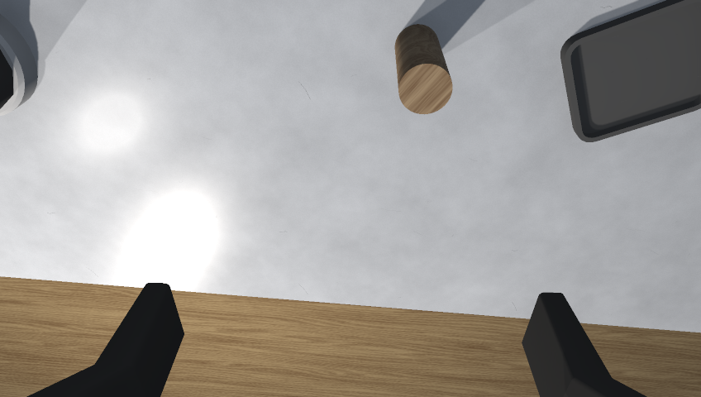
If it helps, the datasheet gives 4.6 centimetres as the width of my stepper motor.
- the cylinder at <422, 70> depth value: 27.4 centimetres
